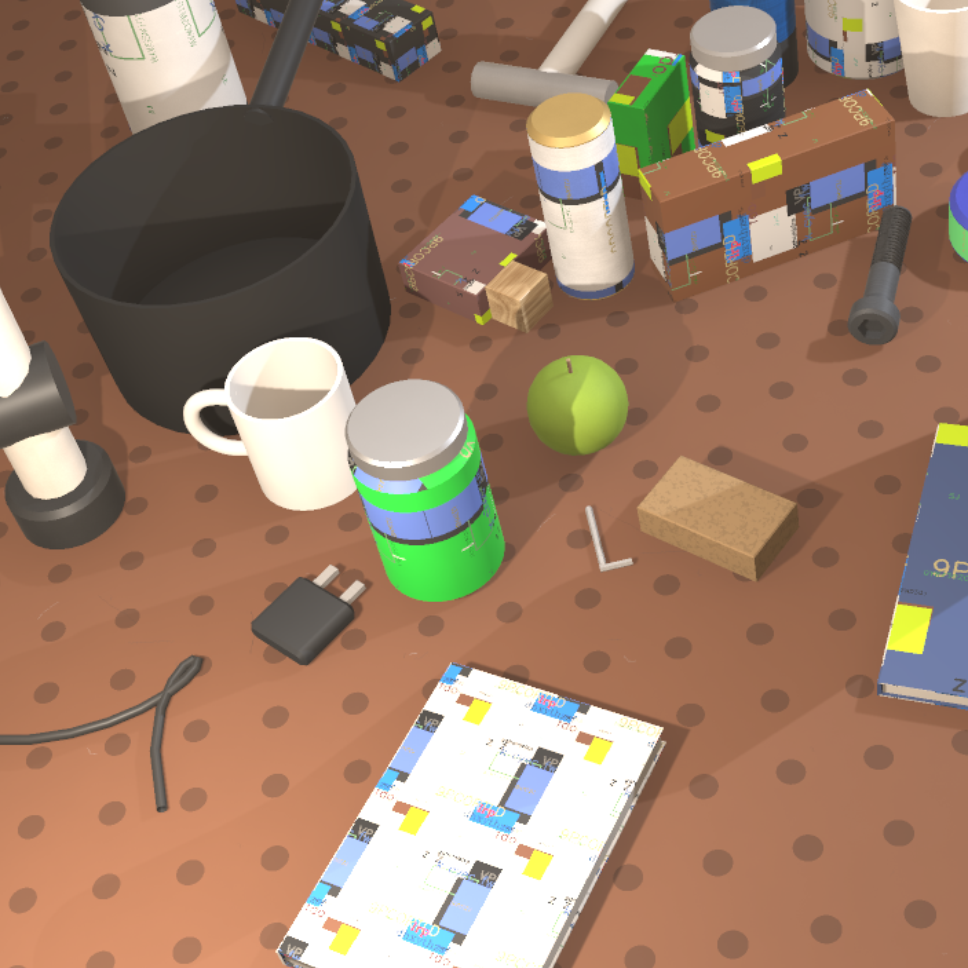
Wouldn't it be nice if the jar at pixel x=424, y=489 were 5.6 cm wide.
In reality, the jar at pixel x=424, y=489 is 7 cm wide.
